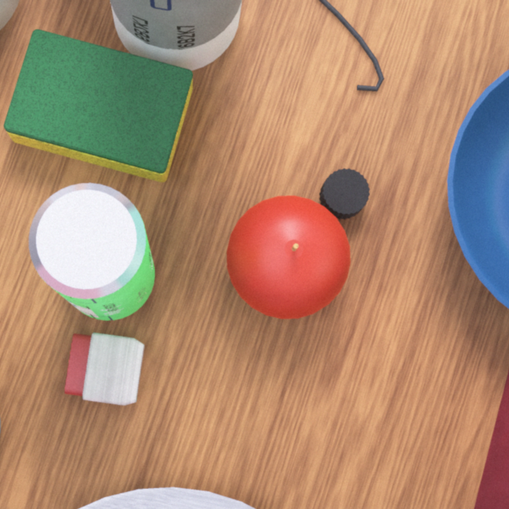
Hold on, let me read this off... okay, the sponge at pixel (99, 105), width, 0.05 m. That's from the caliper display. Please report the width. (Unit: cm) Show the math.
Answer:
Physical size = 5.0 cm (as stated)
No estimate is needed, so the answer is 5.0 cm.
